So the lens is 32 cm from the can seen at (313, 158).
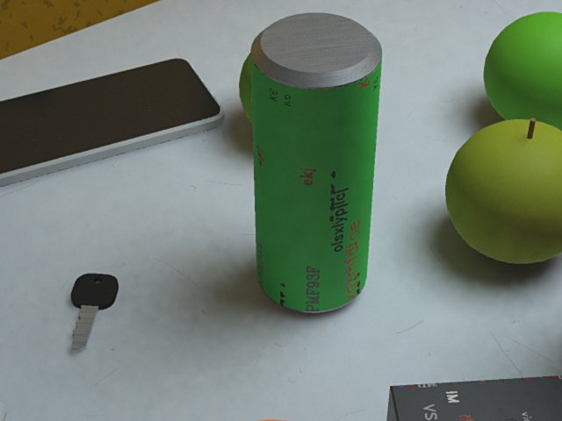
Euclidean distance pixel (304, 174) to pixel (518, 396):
9.3 cm.
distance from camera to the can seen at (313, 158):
32 cm.
